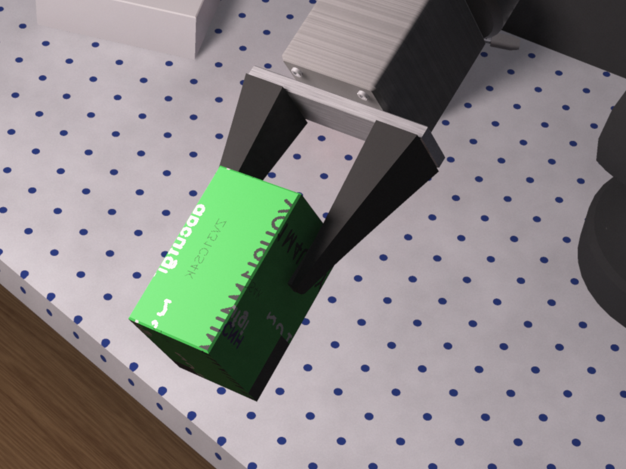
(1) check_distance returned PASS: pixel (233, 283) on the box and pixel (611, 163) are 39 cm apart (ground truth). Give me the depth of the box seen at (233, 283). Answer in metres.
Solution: The camera is 0.616m from the box seen at (233, 283).
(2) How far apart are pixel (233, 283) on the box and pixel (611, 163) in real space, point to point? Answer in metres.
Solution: 0.39m, as you mentioned.
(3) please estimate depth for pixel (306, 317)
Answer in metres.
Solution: 0.969m.
